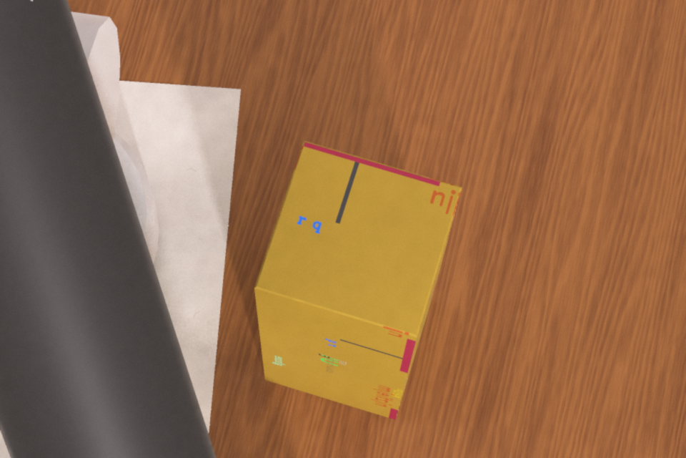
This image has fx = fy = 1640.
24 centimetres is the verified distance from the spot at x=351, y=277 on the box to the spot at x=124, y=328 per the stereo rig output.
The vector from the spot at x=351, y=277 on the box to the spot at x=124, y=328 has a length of 24 centimetres.
